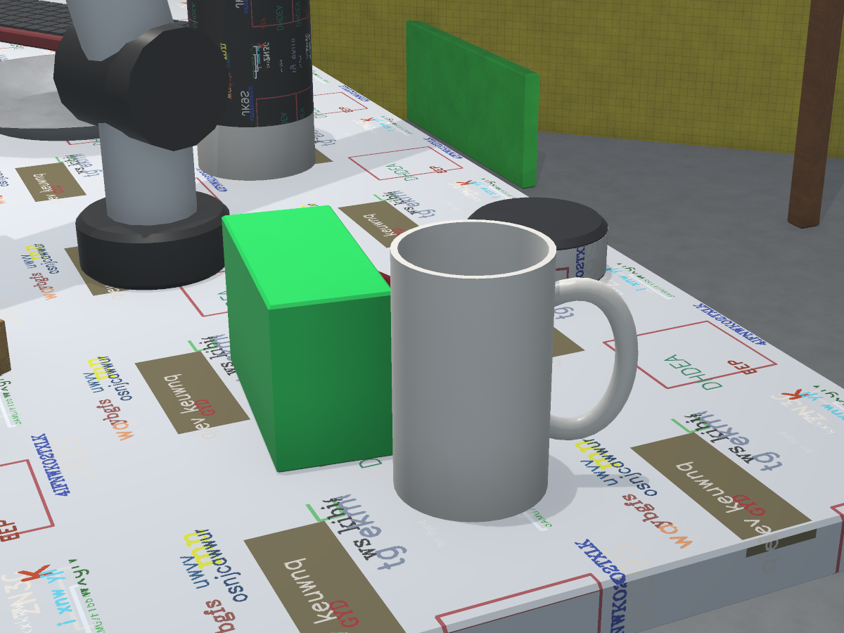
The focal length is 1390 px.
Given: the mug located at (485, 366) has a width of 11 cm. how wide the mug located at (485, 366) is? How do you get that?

Actual span = 11.0 cm (your figure)
Answer: 11.0 cm
